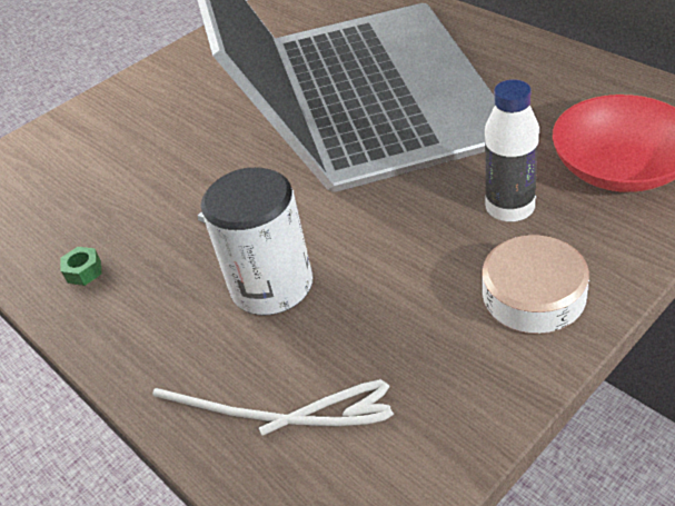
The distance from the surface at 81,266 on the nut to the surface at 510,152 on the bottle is 40 centimeters.
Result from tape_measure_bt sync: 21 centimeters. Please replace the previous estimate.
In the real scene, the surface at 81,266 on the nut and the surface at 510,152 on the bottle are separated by 21 centimeters, point to point.
